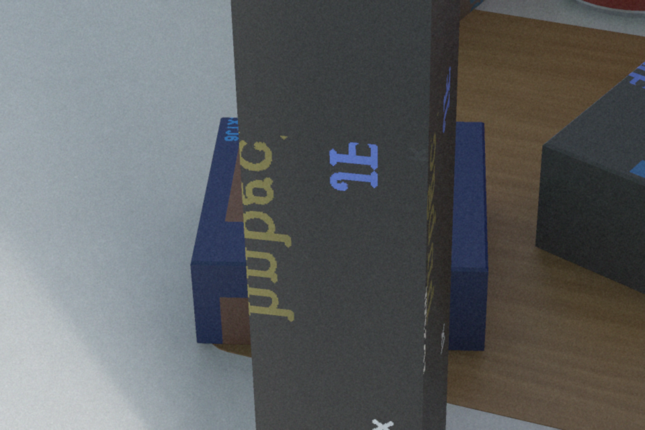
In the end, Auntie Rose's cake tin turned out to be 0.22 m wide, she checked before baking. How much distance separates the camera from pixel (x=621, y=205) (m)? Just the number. 0.461
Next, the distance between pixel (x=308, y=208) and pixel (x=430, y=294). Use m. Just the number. 0.035
